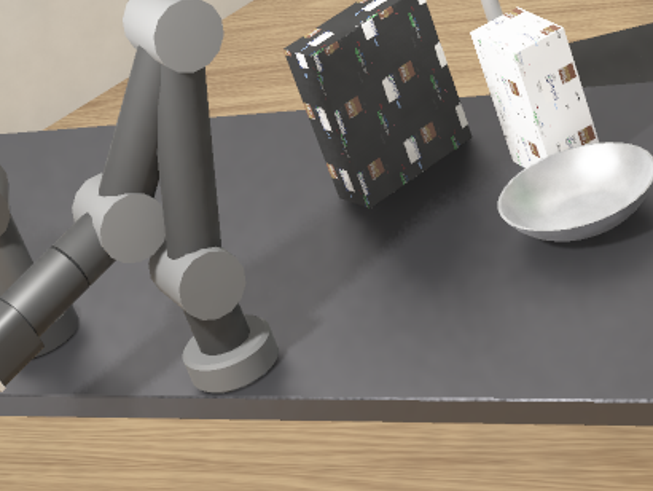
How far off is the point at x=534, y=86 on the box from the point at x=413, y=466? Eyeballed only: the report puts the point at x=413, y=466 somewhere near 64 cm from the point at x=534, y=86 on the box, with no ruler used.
roughly 138 cm
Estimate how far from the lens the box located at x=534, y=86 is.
roughly 217 cm
